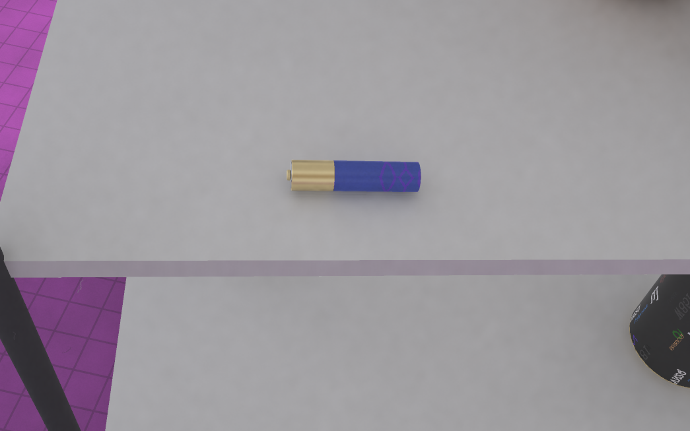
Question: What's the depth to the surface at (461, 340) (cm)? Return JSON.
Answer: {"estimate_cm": 47.6}

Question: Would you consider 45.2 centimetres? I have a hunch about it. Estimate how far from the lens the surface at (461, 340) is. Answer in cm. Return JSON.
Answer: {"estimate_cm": 47.6}

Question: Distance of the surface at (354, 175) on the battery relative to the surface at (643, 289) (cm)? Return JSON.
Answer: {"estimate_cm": 33.4}

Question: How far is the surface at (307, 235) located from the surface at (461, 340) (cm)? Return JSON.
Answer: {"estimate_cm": 25.4}

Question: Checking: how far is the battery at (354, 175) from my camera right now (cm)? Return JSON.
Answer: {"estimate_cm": 25.4}

